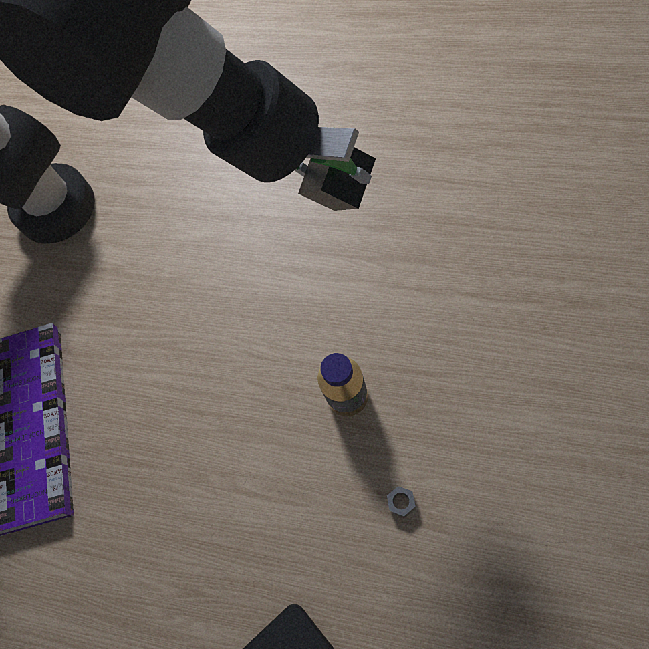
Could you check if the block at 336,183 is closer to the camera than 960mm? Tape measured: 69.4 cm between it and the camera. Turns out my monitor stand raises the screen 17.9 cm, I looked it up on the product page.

yes

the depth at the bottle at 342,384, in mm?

869mm

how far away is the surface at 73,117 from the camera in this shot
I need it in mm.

1288mm

